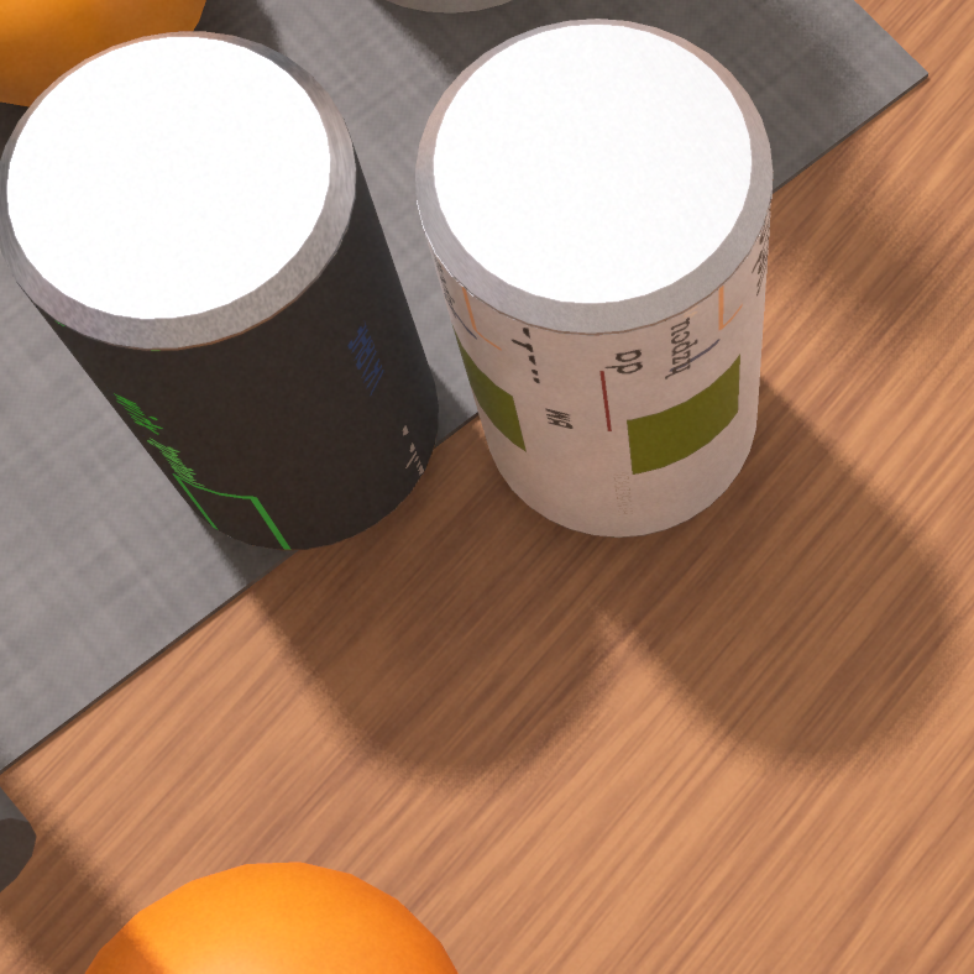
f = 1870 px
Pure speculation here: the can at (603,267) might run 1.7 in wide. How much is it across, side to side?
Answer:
2.6 in
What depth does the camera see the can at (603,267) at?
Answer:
13.2 in
